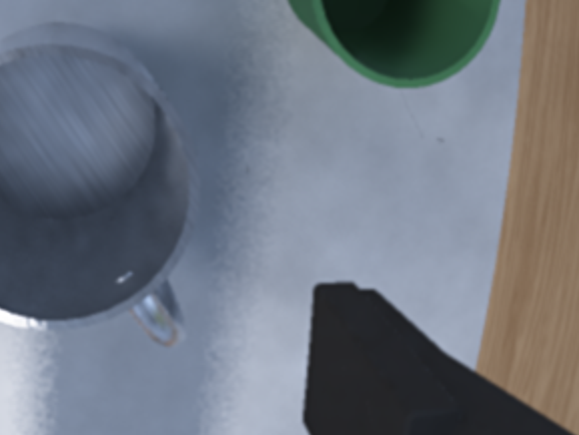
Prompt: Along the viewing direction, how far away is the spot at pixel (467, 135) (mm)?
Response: about 381 mm

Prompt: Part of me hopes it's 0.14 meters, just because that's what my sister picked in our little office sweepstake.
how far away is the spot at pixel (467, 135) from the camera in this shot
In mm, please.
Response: about 381 mm

